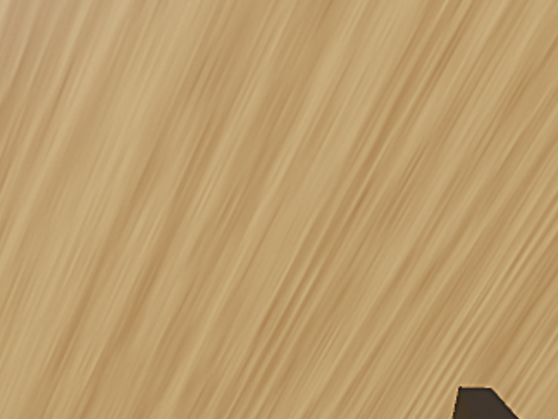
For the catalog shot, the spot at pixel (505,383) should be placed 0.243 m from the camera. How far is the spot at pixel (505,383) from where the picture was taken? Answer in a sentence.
It's roughly 0.305 m from the lens.
